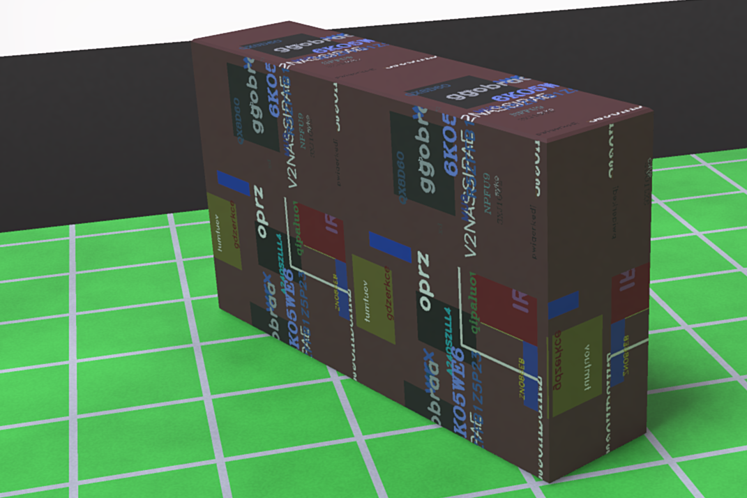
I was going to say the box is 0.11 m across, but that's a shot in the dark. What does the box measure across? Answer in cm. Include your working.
Depth ≈ 40.6 cm
Opposite edges: (380, 394), (460, 62)
Span in the image = √((460 - 380)² + (394 - 62)²) = 342 px
Focal length ≈ 1360 px
Real span = depth × span in the image / focal length = 40.6 × 342 / 1360 = 10.2 cm
